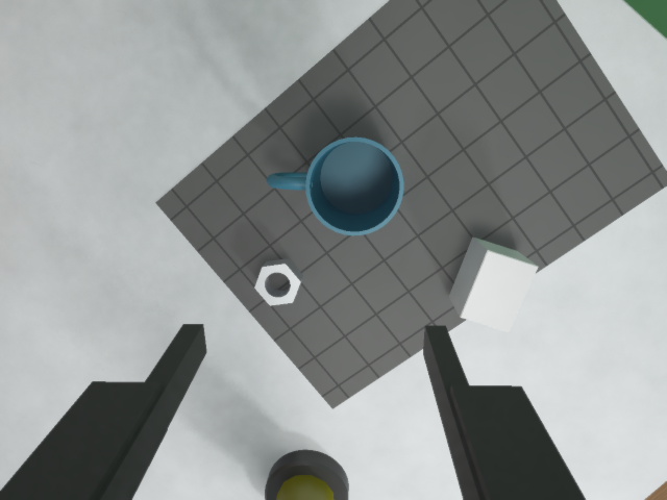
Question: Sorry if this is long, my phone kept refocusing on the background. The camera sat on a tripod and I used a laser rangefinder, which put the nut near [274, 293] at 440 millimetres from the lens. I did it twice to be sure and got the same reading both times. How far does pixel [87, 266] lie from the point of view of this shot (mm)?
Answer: 459

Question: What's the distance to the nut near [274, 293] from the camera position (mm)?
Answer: 440

